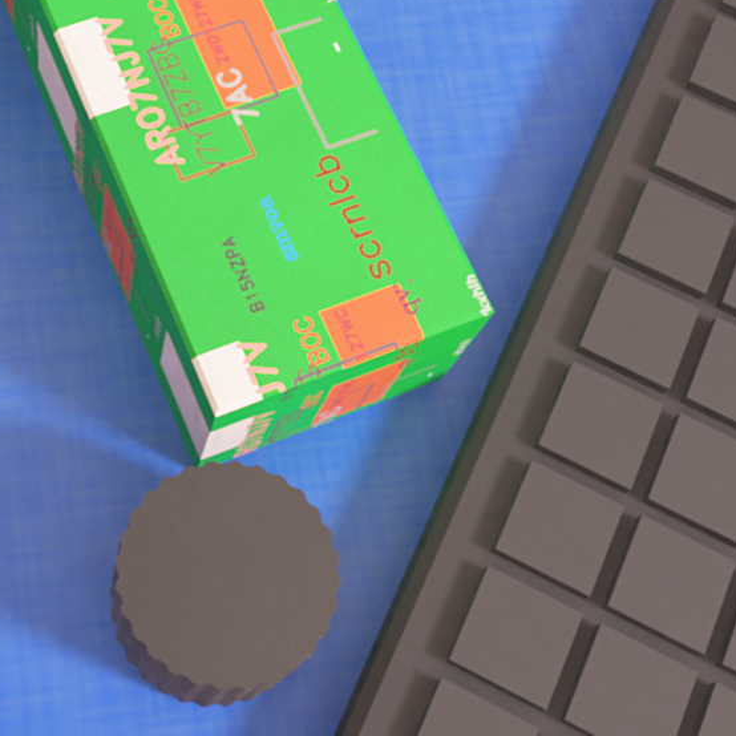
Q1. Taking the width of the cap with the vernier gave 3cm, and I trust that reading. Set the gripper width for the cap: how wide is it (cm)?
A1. 3cm

